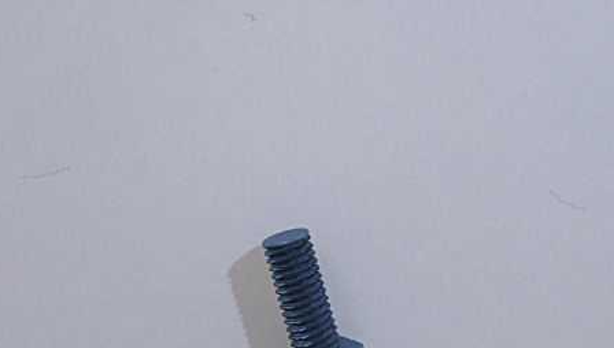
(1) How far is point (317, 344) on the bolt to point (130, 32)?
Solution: Approx. 86 mm.
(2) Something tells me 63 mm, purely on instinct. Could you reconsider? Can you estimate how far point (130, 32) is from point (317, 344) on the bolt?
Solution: Approx. 86 mm.
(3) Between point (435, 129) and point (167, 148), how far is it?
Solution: Approx. 65 mm.
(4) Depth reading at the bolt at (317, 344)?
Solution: Approx. 206 mm.
